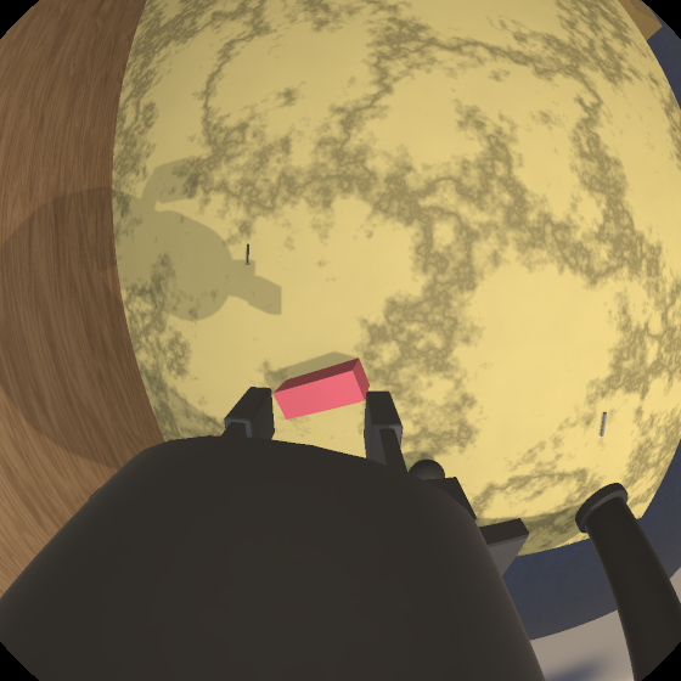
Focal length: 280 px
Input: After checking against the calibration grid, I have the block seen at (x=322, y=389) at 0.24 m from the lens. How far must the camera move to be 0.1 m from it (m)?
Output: 0.14
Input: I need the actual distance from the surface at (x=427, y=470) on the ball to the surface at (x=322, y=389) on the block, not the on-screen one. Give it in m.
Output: 0.129
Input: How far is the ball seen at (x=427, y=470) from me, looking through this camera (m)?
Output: 0.244
